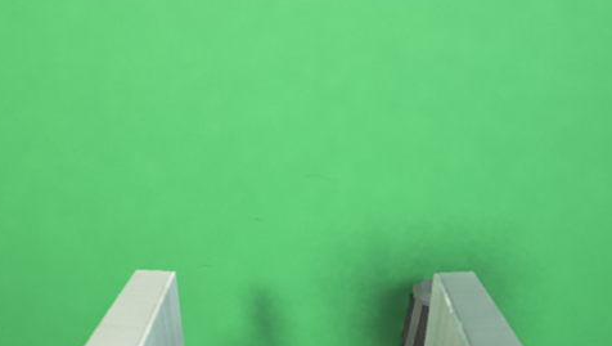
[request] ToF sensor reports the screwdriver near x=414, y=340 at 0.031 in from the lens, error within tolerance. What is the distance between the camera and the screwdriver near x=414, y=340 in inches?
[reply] 0.031 in can't be right. It looks like about 9.4 in.
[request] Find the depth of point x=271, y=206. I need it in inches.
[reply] Roughly 9.2 in
